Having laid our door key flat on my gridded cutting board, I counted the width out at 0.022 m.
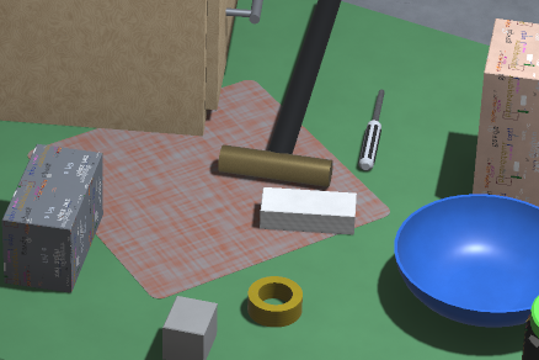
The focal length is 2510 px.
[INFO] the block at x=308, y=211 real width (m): 0.04
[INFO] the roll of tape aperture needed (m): 0.05
